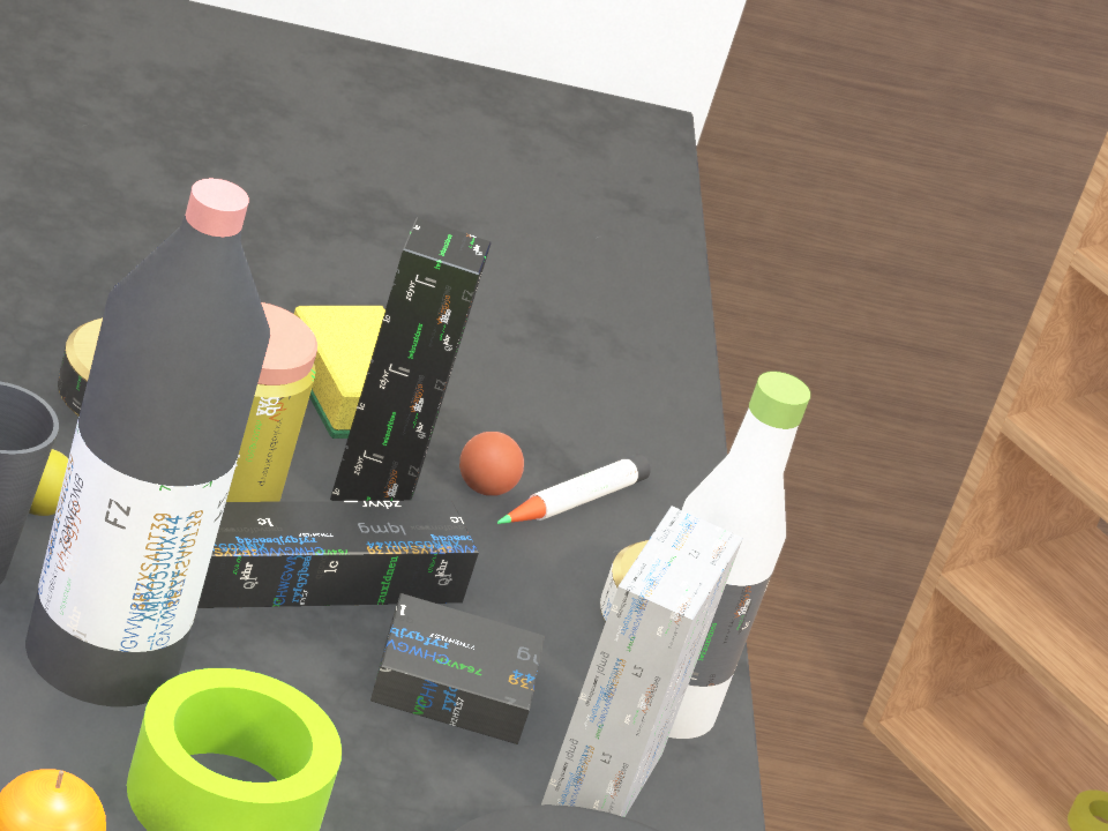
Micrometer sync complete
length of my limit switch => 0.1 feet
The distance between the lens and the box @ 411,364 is 7.1 feet.
